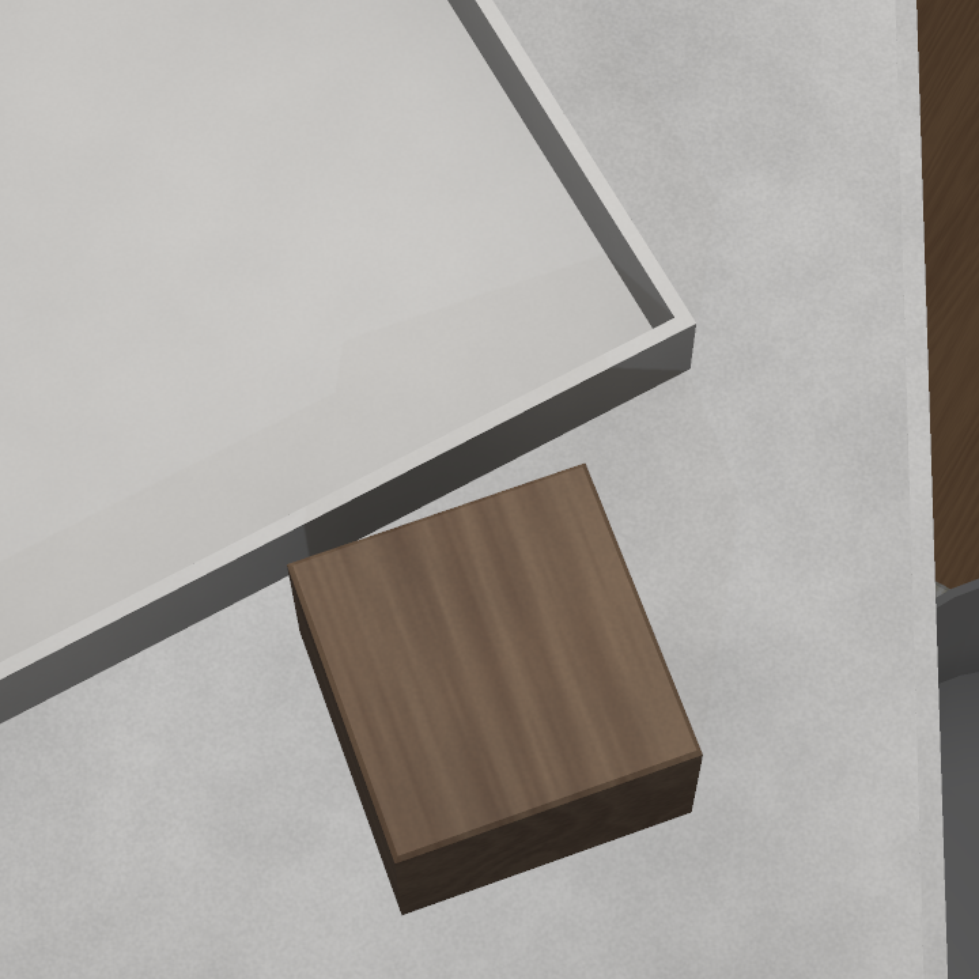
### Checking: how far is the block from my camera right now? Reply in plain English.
51.2 cm from the camera.

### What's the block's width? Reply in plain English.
About 5.4 cm.

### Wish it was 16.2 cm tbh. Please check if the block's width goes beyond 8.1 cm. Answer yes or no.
no

